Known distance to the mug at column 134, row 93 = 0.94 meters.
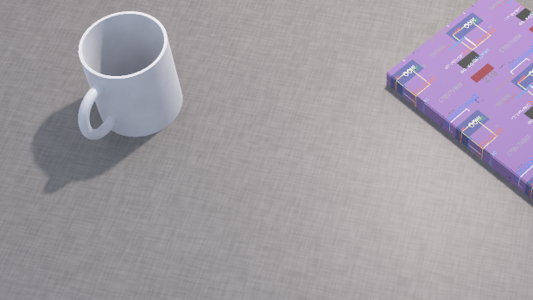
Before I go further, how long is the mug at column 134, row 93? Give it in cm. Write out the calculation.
Depth = 94.0 cm (your figure)
Opposite edges: (123, 12), (132, 135)
Span in pixels = sqrt((132 - 123)^2 + (135 - 12)^2) = 123 px
Focal length: about 1110 px
Actual span = depth * span in pixels / focal length = 94.0 * 123 / 1110 = 10.4 cm
